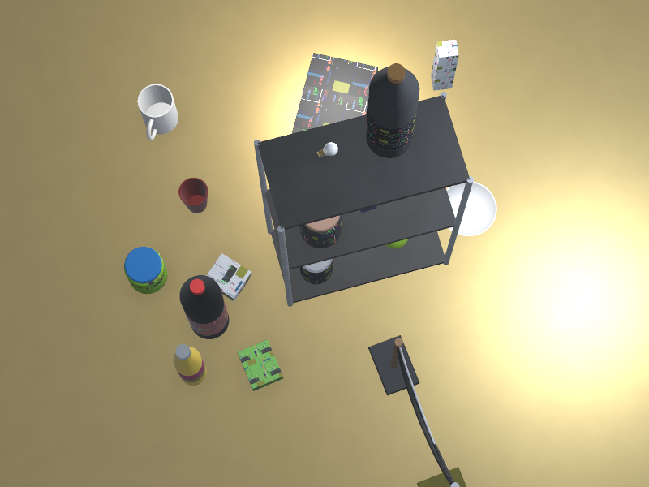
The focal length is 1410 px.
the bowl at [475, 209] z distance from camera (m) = 3.2
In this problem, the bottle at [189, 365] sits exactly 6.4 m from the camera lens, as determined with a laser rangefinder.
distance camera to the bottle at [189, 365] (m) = 6.4
